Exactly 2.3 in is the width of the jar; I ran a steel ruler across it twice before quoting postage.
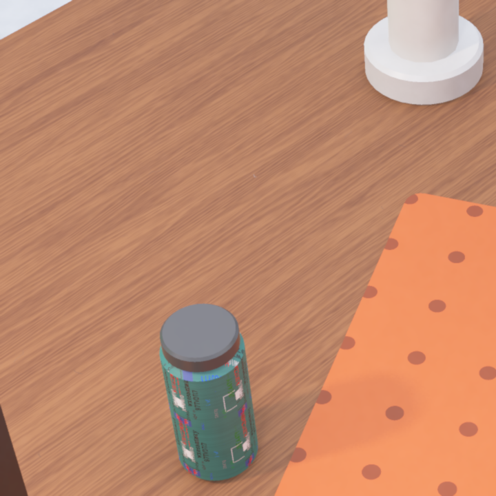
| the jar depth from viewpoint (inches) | 45 |
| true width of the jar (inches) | 2.3 |
